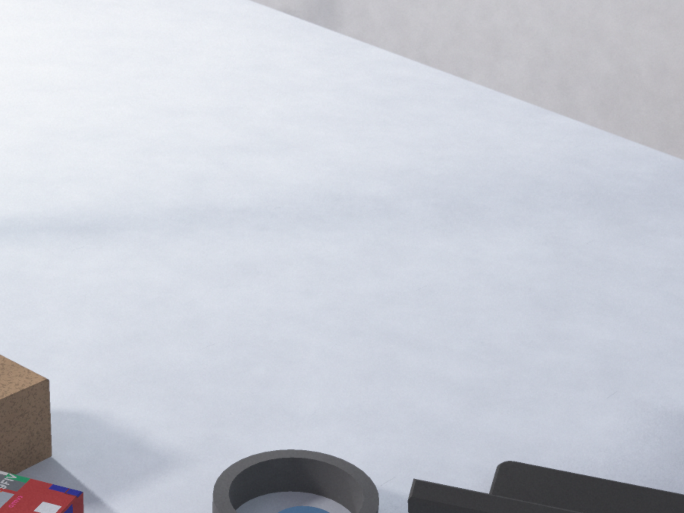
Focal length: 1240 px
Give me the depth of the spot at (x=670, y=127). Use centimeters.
287.3

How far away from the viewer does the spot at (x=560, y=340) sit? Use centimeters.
95.1

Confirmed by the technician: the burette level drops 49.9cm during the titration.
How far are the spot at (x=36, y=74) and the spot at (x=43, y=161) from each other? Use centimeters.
32.5

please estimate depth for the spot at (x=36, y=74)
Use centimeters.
153.4

